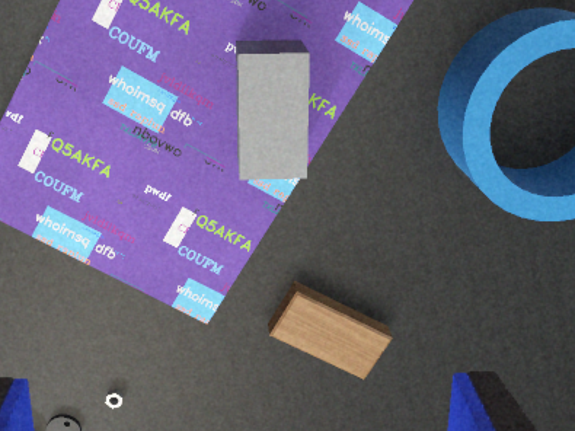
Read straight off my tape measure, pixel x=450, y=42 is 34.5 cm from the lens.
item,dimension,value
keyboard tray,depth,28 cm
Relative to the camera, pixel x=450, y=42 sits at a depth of 34.5 cm.
